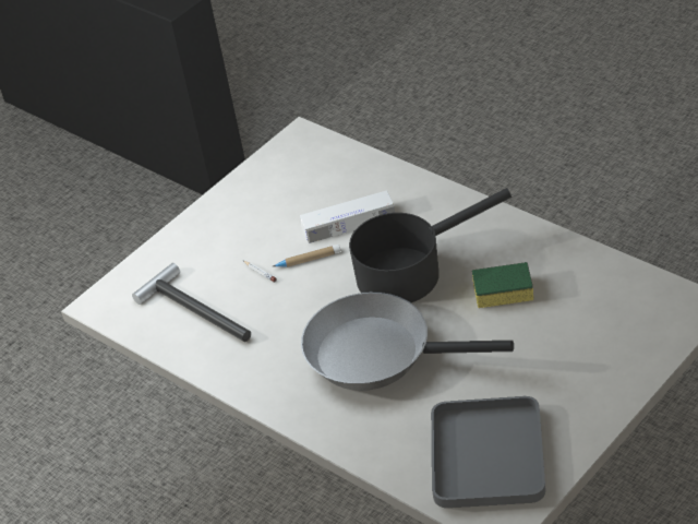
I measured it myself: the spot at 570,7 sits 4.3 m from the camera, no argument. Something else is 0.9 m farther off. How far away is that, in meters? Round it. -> 5.2 m
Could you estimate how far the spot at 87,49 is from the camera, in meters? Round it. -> 3.9 m
